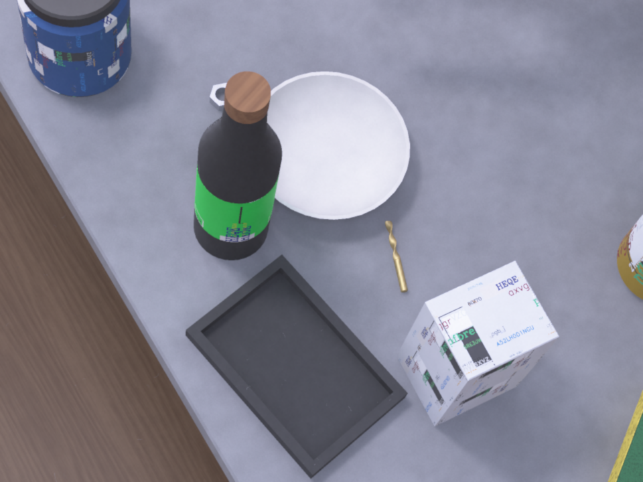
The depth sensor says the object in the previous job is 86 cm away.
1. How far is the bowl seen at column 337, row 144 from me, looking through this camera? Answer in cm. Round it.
117 cm
